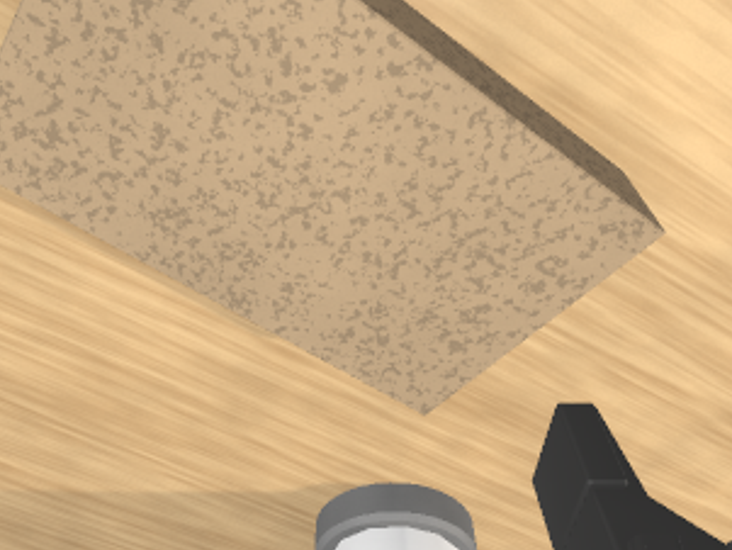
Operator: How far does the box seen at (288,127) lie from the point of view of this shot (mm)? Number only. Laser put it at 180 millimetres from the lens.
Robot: 180
